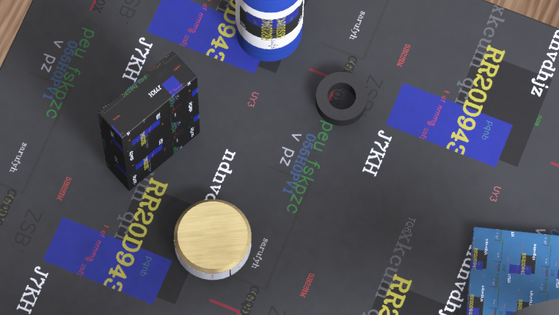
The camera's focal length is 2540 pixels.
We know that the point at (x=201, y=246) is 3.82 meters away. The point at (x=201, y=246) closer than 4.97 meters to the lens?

yep

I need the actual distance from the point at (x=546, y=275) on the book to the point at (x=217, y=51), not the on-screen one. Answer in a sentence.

I get 0.62 meters.

